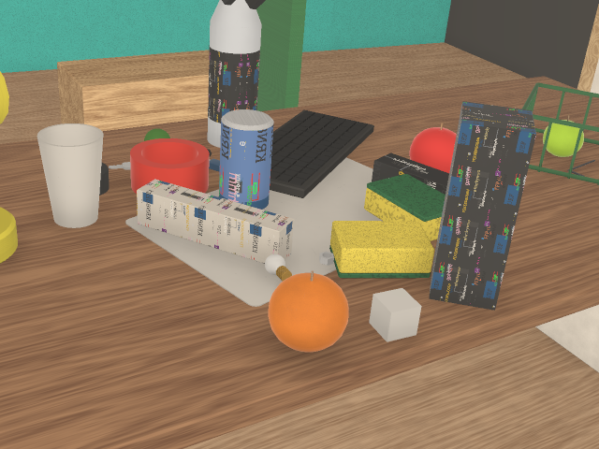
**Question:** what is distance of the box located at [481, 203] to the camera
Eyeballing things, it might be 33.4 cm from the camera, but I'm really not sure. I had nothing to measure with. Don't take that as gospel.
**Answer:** 78.9 cm.

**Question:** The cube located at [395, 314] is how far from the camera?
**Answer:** 76.2 cm.

